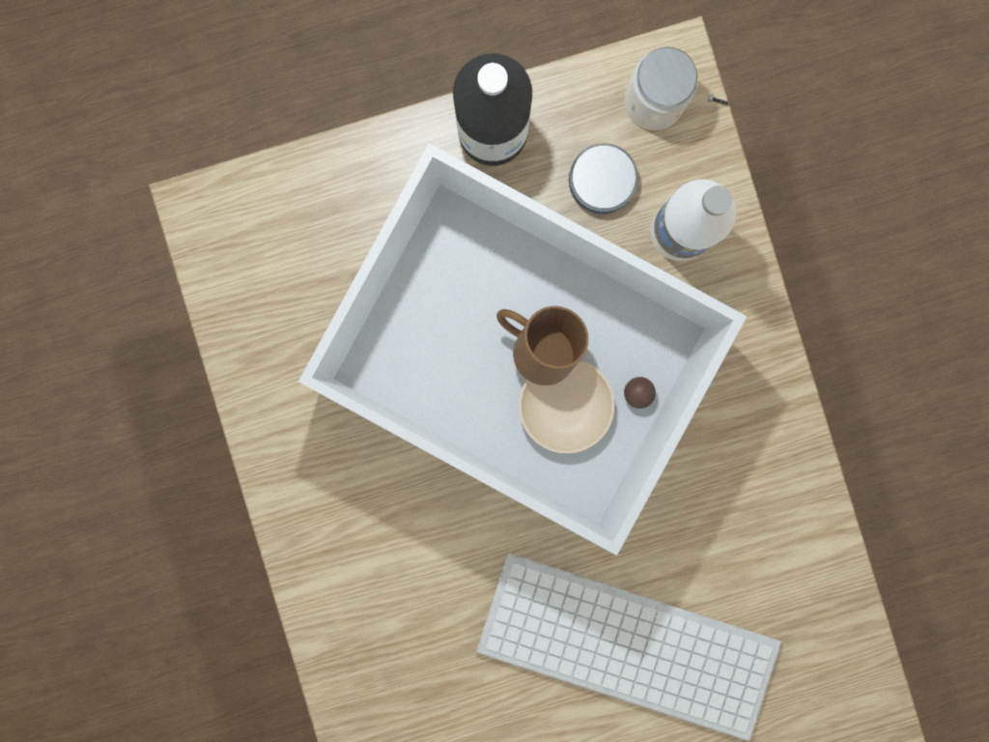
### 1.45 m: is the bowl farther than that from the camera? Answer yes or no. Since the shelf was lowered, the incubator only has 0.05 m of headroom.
Yes.

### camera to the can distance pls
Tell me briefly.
Somewhere near 1.77 m.

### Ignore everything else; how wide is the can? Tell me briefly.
0.08 m or so.

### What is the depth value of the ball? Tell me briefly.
The camera is 1.76 m from the ball.

